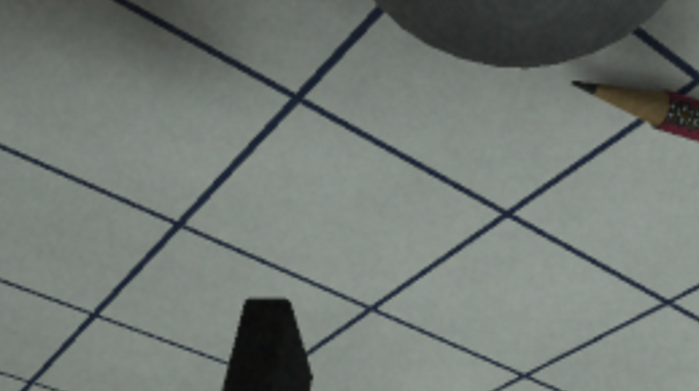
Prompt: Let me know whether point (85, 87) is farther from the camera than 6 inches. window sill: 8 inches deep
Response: yep

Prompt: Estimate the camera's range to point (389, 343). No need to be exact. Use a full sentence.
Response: Point (389, 343) has a depth from the camera of 10 inches.

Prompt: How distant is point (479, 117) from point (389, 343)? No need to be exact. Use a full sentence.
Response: Measured point to point, point (389, 343) and point (479, 117) are 4 inches apart.

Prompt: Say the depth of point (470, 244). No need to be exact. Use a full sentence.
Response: Point (470, 244) sits 8 inches from the camera.

